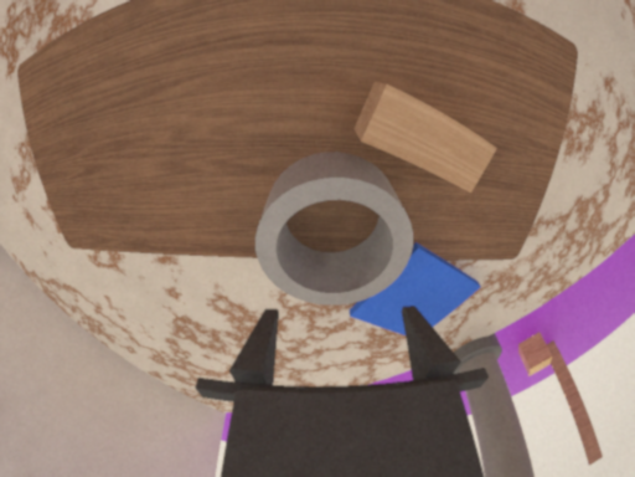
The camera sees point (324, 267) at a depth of 22 cm.
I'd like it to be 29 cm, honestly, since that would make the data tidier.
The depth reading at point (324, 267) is 22 cm.
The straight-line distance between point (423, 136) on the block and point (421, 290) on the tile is 16 cm.
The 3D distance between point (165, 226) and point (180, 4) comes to 18 cm.
